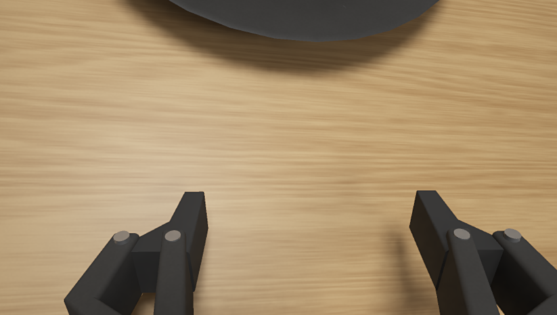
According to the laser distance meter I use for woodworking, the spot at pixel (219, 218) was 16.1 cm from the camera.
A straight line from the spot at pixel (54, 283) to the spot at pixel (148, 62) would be 9.2 cm long.
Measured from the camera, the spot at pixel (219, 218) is 16.1 cm away.
